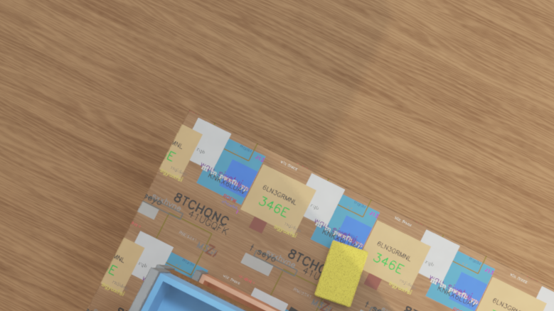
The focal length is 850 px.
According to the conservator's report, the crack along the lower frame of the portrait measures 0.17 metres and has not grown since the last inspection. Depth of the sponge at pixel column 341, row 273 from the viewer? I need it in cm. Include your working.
Physical size ≈ 10.6 cm
Endpoints: (332, 301), (350, 246)
Size in the image = √((350 - 332)² + (301 - 246)²) = 58 px
Distance from the camera = focal length · physical size / size in the image = 850 · 10.6 / 58 = 155.3 cm
